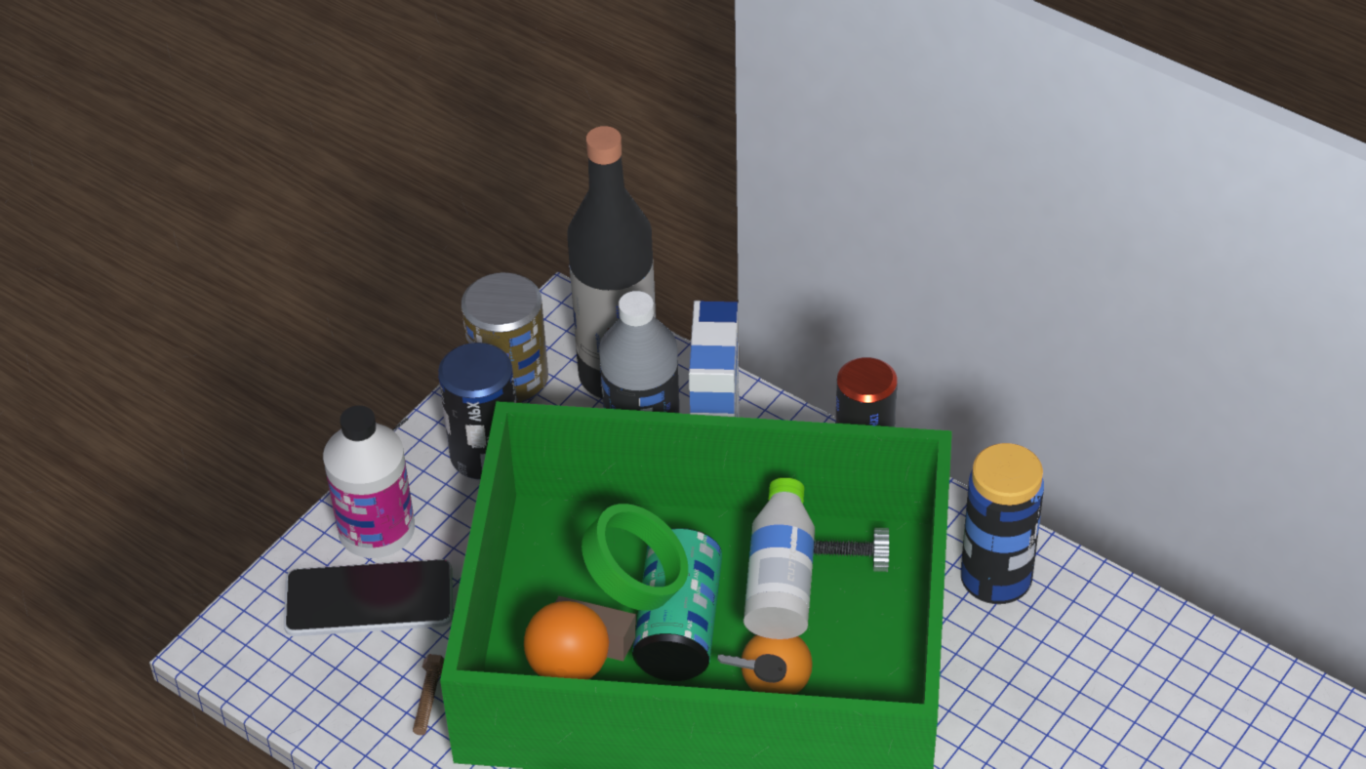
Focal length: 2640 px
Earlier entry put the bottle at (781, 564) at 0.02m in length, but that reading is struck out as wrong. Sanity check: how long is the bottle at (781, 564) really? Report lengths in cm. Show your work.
Distance from the camera ≈ 223.3 cm
Opposite edges: (774, 638), (788, 478)
Size in the image = √((788 - 774)² + (638 - 478)²) = 161 px
Actual size = distance from the camera × size in the image / focal length = 223.3 × 161 / 2640 = 13.6 cm
